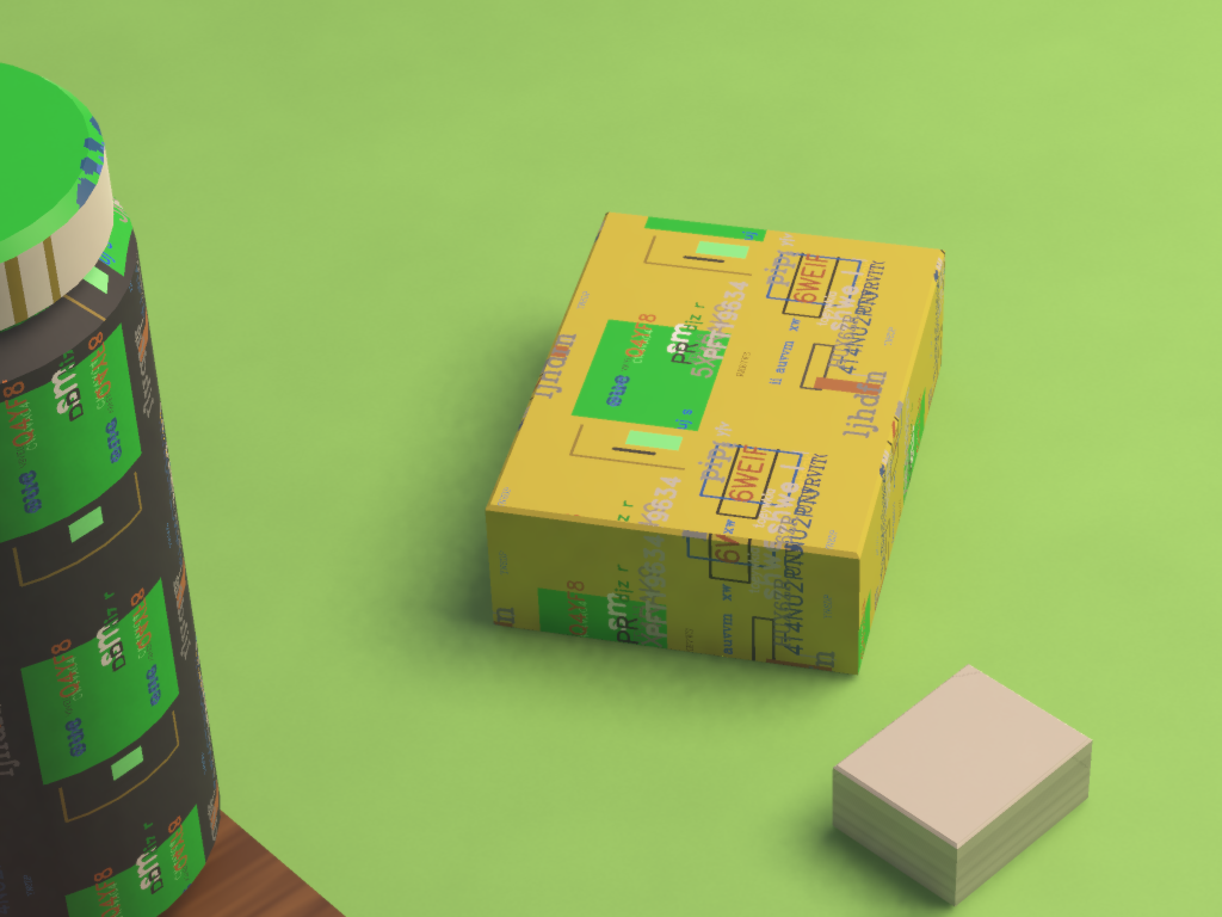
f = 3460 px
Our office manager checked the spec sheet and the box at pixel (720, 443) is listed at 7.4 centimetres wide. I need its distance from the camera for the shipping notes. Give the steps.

Real size: about 7.4 cm (as stated)
Opposite edges: (526, 410), (913, 464)
Size in pixels = sqrt((913 - 526)^2 + (464 - 410)^2) = 391 px
Depth = focal length * real size / size in pixels = 3460 * 7.4 / 391 = 65.5 cm
